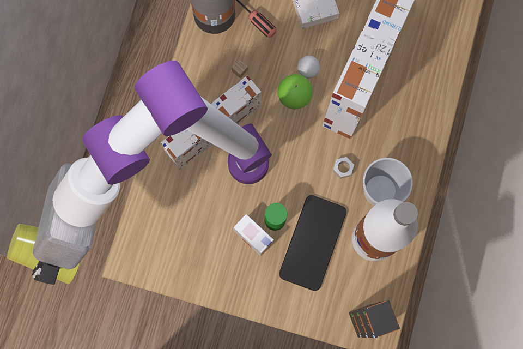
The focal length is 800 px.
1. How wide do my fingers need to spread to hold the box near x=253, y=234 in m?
0.03
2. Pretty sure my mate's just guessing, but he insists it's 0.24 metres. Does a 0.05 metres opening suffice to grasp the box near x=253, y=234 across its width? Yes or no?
yes
